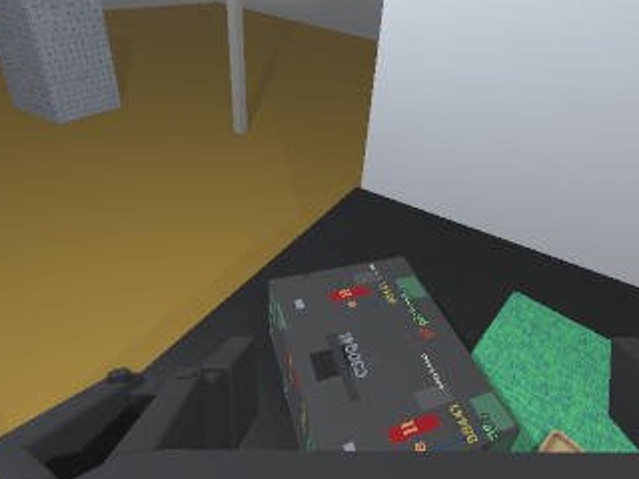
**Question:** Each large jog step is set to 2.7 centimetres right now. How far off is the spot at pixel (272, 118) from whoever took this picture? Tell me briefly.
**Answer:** Depth: 255.1 centimetres.

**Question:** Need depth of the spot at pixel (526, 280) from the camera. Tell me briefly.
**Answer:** 57.3 centimetres, roughly.

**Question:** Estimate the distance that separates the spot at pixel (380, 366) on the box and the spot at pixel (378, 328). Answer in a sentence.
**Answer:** That's roughly 4.1 centimetres.

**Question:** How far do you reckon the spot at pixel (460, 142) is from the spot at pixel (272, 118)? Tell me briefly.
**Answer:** Straight line: 203.9 centimetres.

